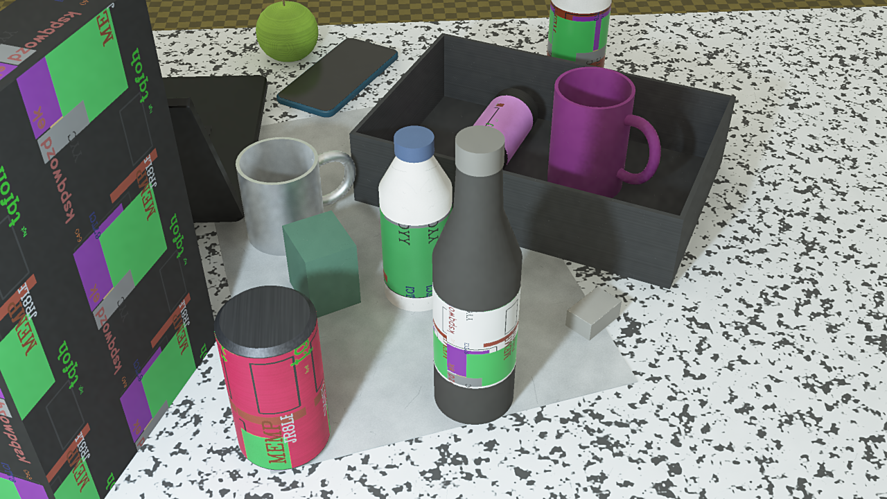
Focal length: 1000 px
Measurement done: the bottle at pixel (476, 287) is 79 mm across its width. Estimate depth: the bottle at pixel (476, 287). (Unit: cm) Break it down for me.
True span ≈ 7.9 cm (given)
Endpoints: (432, 275), (520, 275)
Apparent span = 520 − 432 = 88 px
Depth = focal length × true span / apparent span = 1000 × 7.9 / 88 = 89.8 cm
